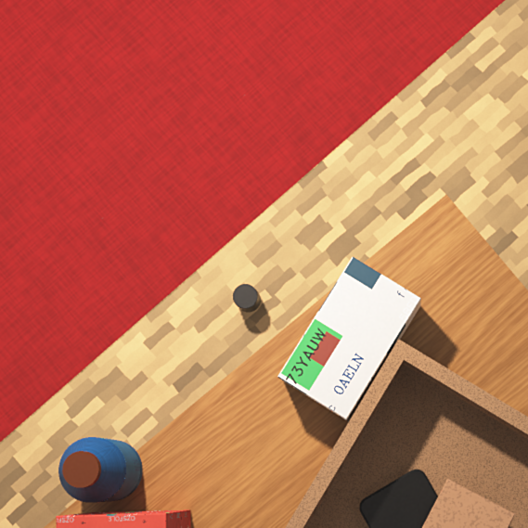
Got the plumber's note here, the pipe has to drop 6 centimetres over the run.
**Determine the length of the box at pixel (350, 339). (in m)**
The overall length of the box at pixel (350, 339) works out to 0.13 metres.

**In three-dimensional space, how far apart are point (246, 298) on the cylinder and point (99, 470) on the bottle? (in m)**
The vector from point (246, 298) on the cylinder to point (99, 470) on the bottle has a length of 0.22 metres.

